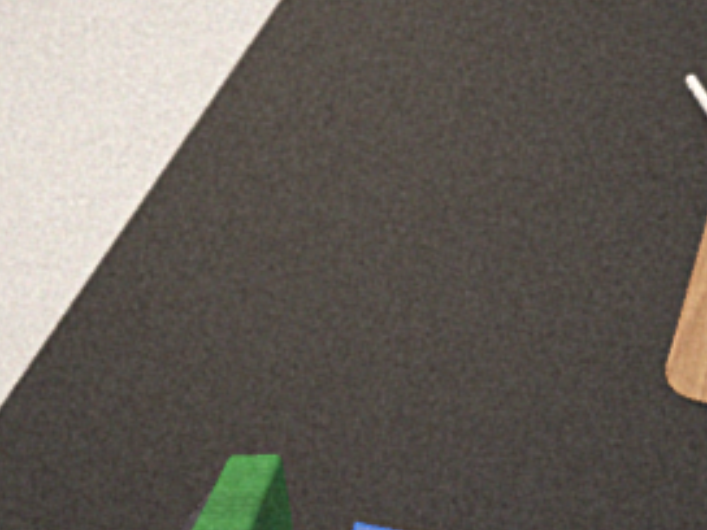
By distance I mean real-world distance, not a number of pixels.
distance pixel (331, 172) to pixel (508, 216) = 7.4 centimeters
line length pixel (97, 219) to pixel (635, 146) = 111.4 centimeters
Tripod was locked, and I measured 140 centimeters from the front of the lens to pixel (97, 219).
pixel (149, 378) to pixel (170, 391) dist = 1 centimeter
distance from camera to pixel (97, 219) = 140 centimeters
